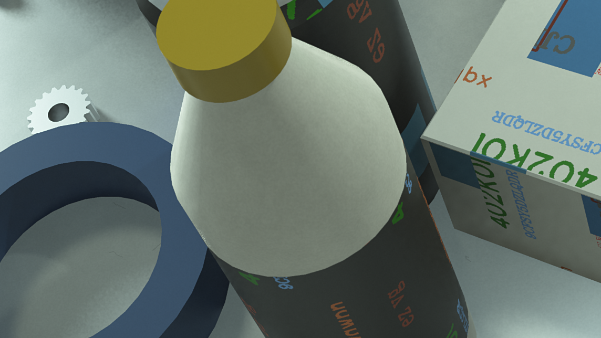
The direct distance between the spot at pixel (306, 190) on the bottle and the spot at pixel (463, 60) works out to 191 mm.
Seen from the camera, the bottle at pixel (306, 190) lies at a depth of 382 mm.
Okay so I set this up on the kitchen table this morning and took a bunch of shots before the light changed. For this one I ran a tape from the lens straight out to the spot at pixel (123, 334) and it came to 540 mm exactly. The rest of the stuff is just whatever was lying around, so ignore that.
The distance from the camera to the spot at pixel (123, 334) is 540 mm.
